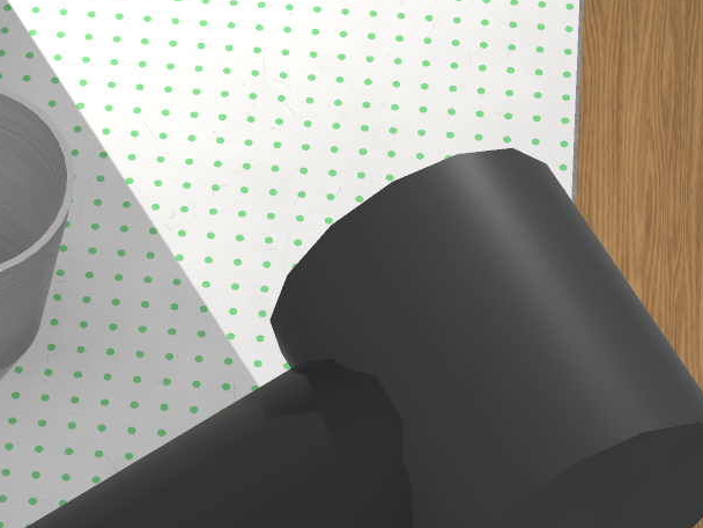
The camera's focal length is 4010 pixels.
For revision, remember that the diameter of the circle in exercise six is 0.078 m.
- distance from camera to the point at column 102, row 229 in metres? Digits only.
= 1.621
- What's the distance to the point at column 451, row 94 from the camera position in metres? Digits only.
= 1.666
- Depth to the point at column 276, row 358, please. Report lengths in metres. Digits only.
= 1.591
